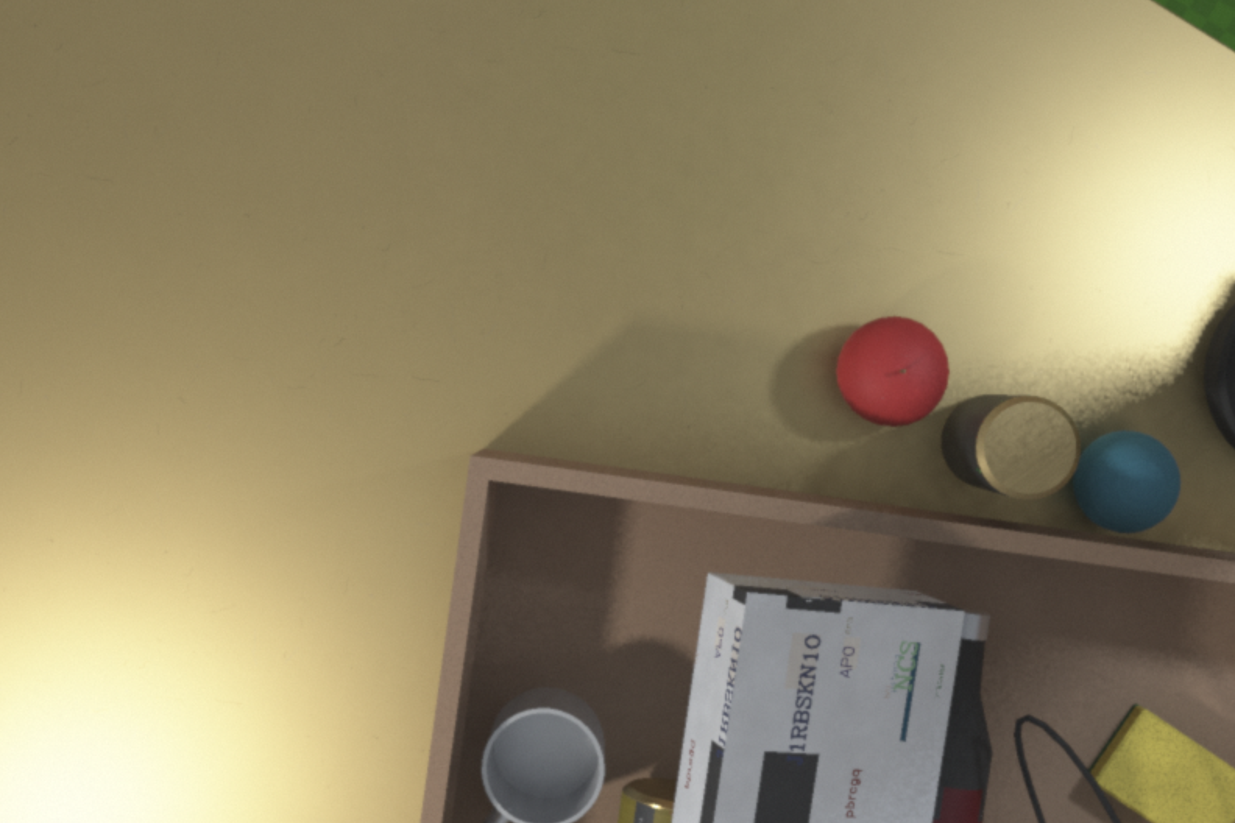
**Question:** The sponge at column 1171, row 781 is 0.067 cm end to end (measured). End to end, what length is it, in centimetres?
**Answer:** I think there's been a mix-up: it looks like 10.3 cm, not 0.067 cm.

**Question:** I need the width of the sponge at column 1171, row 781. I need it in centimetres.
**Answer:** 6.2 cm

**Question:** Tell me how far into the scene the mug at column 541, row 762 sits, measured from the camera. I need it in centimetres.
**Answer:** 120 cm

